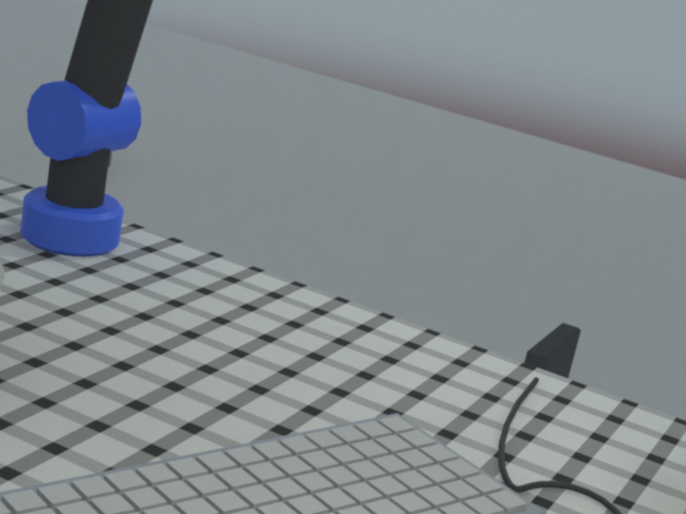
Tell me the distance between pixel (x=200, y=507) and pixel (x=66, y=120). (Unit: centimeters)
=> 41.8cm.
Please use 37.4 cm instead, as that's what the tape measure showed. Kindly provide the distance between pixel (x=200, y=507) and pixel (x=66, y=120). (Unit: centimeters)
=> 37.4cm.
